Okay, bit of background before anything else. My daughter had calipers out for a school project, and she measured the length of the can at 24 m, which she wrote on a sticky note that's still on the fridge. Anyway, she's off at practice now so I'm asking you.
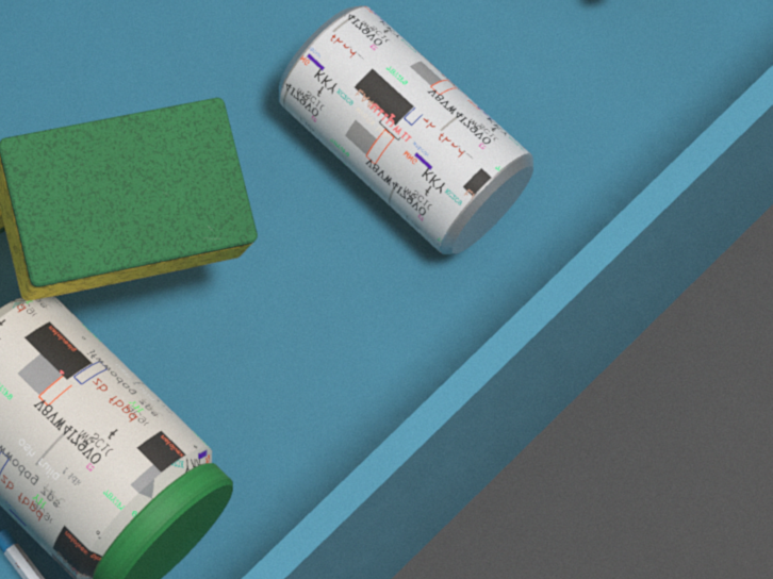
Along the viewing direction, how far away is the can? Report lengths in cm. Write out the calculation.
24 m can't be right, so I'll go by the picture.
Actual size: about 13.1 cm
Edges: (307, 41), (501, 217)
Size in pixels = sqrt((501 - 307)^2 + (217 - 41)^2) = 262 px
Focal length: about 2760 px
Depth = focal length * actual size / size in pixels = 2760 * 13.1 / 262 = 138.0 cm
